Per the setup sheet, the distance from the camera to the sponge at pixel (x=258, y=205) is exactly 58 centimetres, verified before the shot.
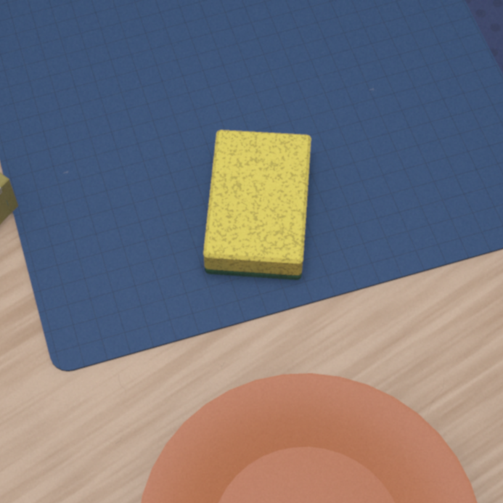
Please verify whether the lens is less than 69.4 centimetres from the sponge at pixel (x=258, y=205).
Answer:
Yes.
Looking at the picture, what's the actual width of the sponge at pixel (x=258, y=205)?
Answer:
4.7 centimetres.
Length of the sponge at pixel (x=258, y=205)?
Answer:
7.5 centimetres.
